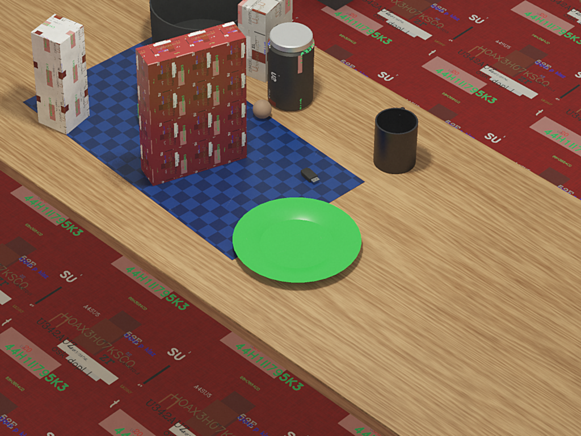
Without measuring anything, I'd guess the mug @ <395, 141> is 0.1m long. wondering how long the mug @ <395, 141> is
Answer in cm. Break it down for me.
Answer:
Distance from the camera ≈ 388.7 cm
Edges: (394, 174), (397, 108)
Size in the image = √((397 − 394)² + (174 − 108)²) = 66 px
Focal length ≈ 2100 px
Actual size = distance from the camera × size in the image ÷ focal length = 388.7 × 66 ÷ 2100 = 12.2 cm
